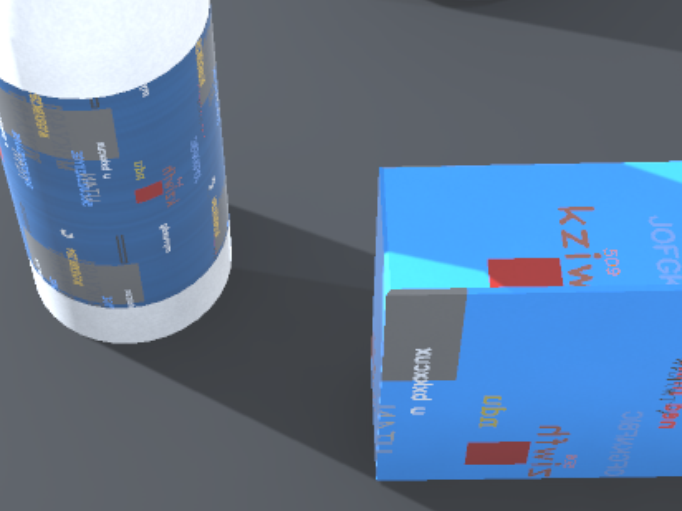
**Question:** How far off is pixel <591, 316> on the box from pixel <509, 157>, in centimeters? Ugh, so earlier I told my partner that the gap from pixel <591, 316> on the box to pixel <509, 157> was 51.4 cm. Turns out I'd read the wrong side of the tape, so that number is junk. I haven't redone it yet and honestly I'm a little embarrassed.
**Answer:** Around 11 cm.

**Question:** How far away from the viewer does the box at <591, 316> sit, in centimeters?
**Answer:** Roughly 28.4 cm from the viewpoint.

